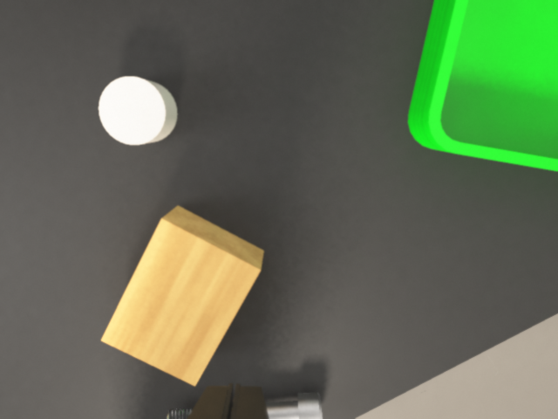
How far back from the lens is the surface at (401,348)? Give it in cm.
14.8
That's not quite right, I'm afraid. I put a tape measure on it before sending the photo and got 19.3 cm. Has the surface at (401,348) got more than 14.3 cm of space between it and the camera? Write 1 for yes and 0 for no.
1
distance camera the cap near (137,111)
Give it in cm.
15.5
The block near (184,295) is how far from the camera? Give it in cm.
16.3
